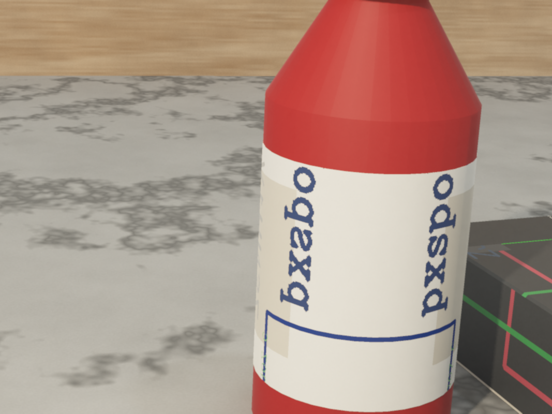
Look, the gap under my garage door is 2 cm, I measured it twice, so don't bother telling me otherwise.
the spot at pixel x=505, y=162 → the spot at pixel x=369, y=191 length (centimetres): 36
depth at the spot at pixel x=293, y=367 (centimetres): 30
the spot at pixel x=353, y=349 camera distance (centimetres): 29
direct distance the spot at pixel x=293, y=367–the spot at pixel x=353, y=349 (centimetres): 2
